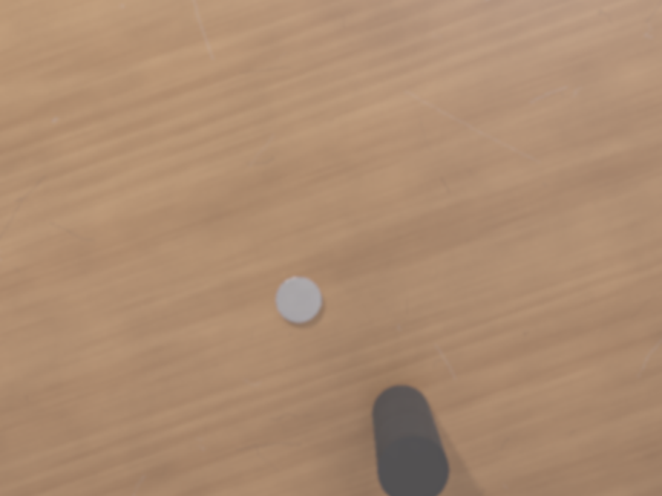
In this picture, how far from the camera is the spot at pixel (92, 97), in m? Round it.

0.35 m

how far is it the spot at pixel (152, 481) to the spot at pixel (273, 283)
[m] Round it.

0.1 m

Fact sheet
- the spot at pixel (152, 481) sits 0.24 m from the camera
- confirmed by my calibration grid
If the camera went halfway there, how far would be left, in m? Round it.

0.12 m

